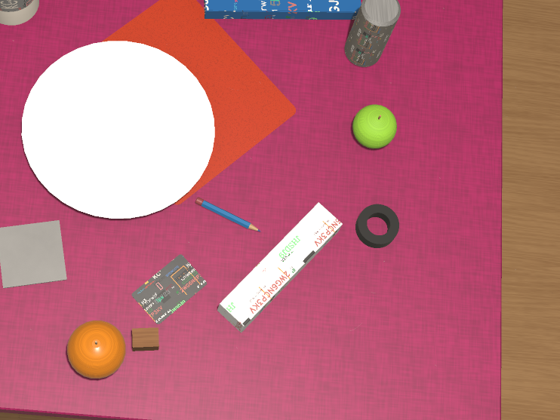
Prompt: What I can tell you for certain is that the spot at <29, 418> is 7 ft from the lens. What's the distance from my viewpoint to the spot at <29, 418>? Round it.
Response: 7 ft

